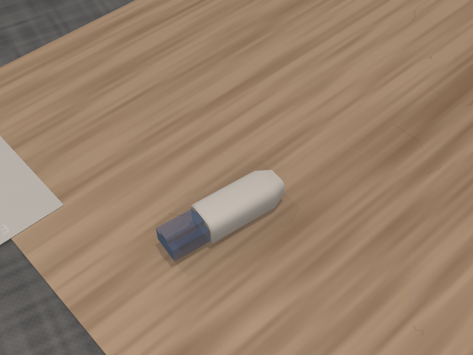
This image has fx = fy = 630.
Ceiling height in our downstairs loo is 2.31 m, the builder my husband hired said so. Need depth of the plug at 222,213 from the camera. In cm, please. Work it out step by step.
True size ≈ 1.5 cm
Edges: (211, 194), (232, 231)
Size in pixels = √((232 − 211)² + (231 − 194)²) = 43 px
Distance from the camera = focal length × true size / size in pixels = 630 × 1.5 / 43 = 22.0 cm
